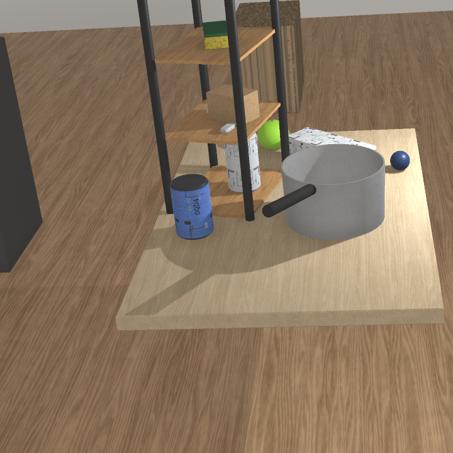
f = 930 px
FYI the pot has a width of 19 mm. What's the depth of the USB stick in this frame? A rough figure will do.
184 centimeters
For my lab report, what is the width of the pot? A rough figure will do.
About 19 centimeters, going by the photo. Is 19 mm a typo?
